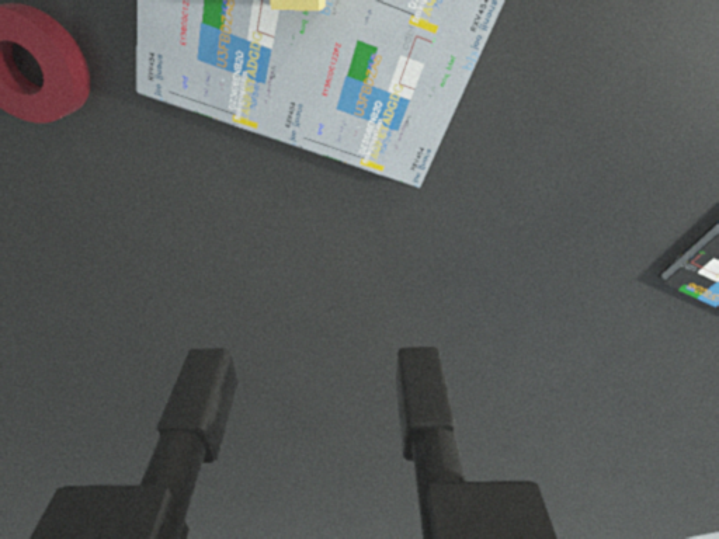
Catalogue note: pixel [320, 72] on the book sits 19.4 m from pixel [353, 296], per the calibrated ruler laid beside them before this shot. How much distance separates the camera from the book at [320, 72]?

25.9 centimeters

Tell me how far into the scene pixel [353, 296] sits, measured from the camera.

38.5 centimeters

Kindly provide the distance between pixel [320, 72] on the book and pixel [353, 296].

19.4 m can't be right. It looks like about 19.4 centimeters.

